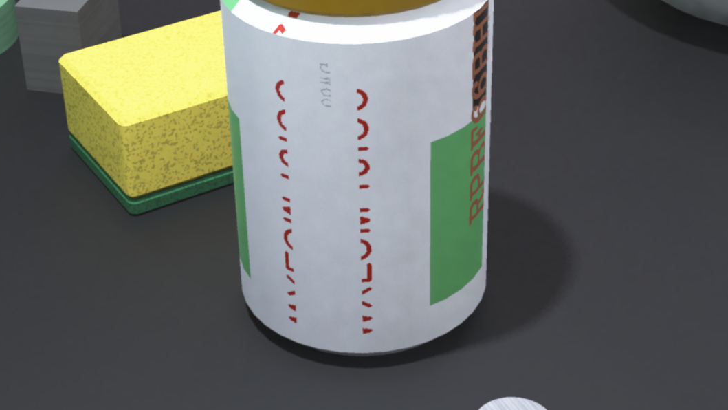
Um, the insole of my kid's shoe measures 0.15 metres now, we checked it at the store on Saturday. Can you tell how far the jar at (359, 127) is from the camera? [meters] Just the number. 0.413
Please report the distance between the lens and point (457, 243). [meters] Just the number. 0.447
